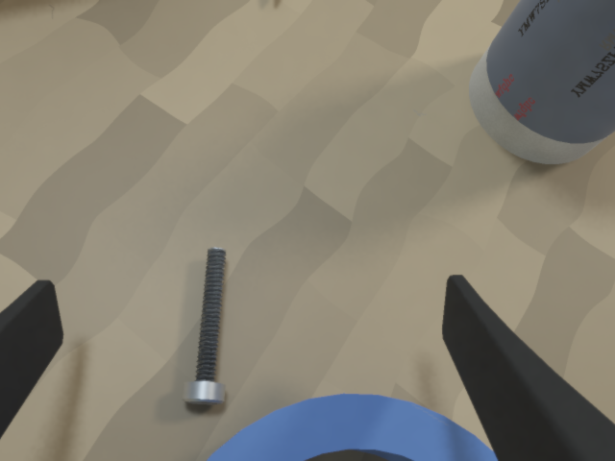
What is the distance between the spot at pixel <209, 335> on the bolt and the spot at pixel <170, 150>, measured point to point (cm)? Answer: 6.6
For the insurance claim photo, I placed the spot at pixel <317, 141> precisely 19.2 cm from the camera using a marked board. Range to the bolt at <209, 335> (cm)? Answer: 15.2
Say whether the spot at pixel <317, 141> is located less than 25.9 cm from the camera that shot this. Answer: Yes
